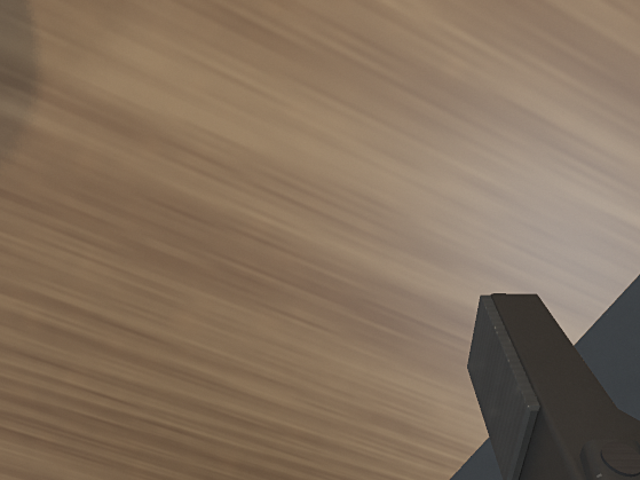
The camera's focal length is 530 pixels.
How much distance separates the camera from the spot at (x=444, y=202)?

Looks like 187 mm.

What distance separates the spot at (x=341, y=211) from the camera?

It's about 189 mm away.

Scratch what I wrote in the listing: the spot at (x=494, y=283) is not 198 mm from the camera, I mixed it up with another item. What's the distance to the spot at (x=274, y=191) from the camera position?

Roughly 185 mm from the viewpoint.

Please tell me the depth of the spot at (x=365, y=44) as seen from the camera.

Maybe 161 mm.

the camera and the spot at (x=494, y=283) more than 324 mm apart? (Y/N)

N

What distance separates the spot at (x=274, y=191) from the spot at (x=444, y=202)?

Just about 60 mm.

